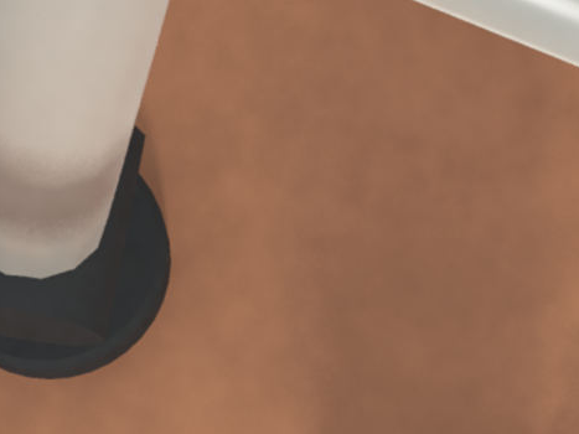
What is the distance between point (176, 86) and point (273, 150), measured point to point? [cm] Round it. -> About 6 centimeters
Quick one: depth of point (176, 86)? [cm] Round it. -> About 125 centimeters
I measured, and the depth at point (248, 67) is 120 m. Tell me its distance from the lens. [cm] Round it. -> 120 m can't be right. It looks like about 125 centimeters.
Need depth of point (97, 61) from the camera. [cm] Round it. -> About 73 centimeters
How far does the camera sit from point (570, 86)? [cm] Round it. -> About 124 centimeters
